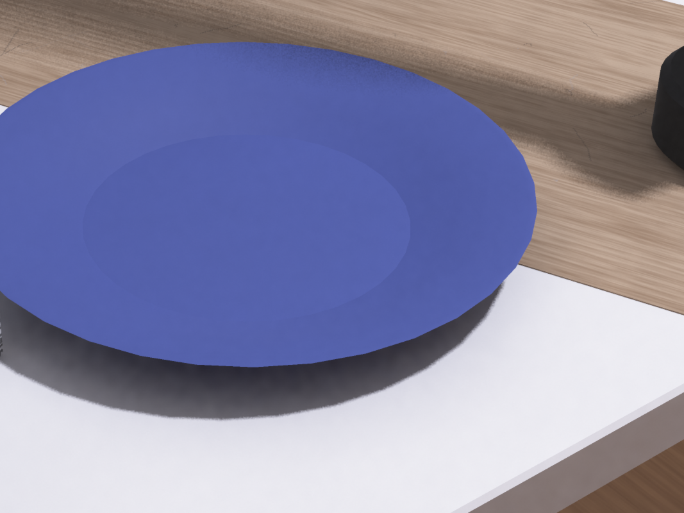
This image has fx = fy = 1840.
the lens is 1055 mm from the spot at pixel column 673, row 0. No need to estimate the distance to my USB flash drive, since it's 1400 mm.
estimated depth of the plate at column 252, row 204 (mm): 862
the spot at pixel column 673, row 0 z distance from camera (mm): 1055
